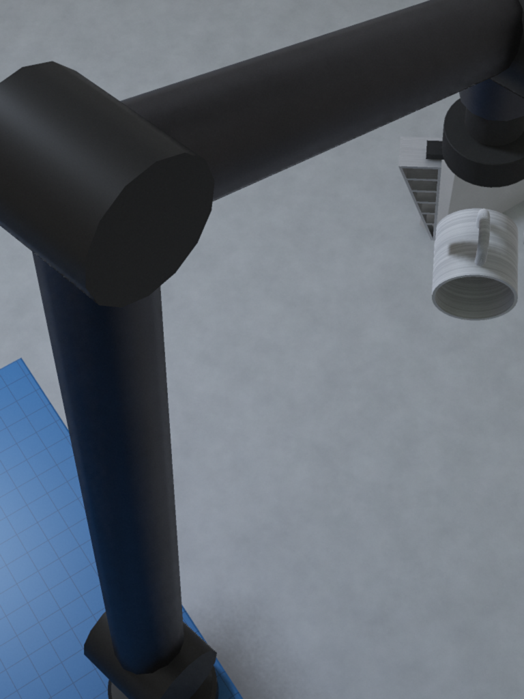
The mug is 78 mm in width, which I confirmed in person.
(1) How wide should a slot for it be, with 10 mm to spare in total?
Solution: 88 mm.
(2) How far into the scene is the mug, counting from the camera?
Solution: Approximately 1014 mm.
